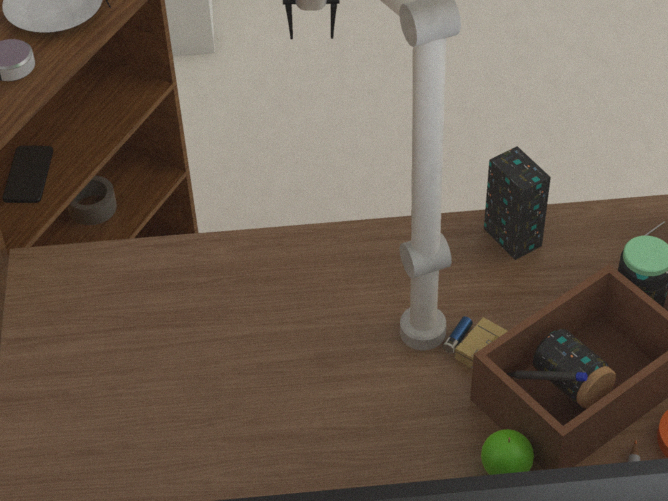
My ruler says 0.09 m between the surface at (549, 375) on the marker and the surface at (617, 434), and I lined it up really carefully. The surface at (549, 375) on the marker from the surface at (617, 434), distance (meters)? 0.09 m
